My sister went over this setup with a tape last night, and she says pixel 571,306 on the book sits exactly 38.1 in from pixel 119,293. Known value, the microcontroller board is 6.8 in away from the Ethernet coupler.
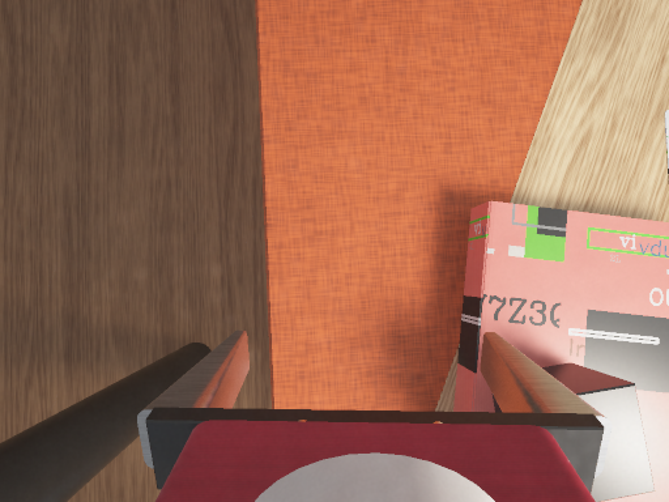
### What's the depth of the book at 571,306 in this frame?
Around 9 in

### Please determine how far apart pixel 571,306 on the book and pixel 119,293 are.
38.1 in

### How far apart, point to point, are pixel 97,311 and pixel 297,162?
Around 35.3 in

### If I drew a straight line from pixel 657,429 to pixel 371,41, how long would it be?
Around 11 in

